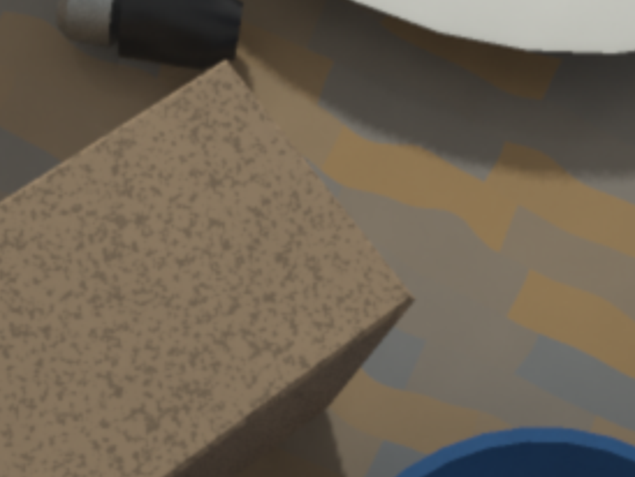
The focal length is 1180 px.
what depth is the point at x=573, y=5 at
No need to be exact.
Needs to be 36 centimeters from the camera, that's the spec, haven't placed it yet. 28 centimeters
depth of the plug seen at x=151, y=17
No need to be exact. 26 centimeters
